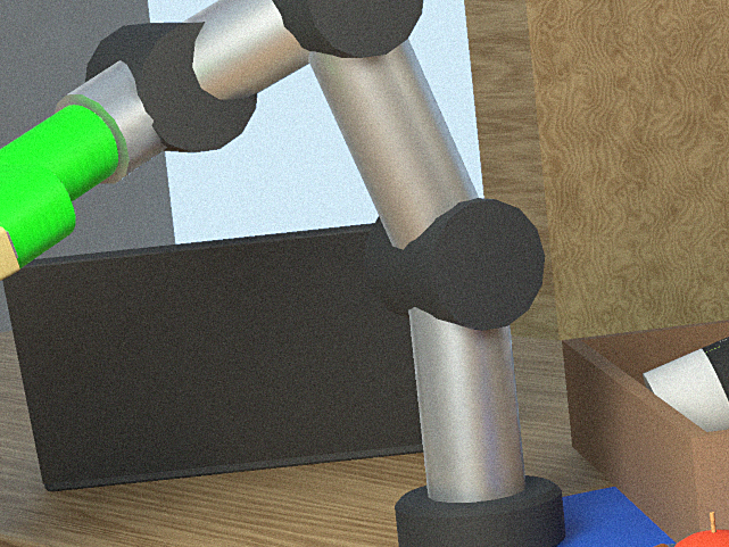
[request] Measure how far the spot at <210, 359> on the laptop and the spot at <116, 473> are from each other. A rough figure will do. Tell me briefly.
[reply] It comes to 12 cm.
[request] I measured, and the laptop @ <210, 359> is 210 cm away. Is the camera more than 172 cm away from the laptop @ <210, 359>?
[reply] yep
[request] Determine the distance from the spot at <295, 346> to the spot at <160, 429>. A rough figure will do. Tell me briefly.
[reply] I get 12 cm.
